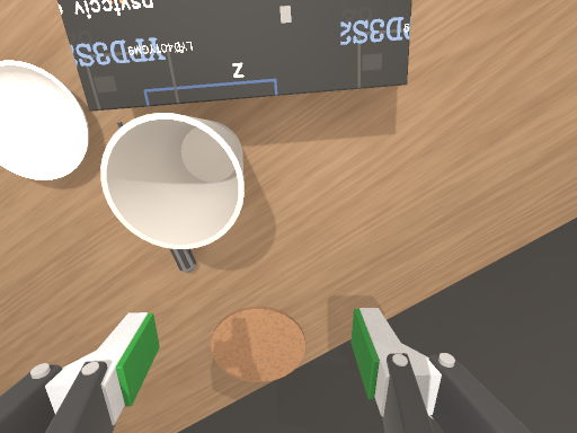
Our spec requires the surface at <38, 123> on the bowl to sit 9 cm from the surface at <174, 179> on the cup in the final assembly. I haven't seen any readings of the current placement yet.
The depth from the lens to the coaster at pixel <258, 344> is 32 cm.
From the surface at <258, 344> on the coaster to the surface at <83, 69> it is 27 cm.
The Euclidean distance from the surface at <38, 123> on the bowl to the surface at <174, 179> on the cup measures 11 cm.
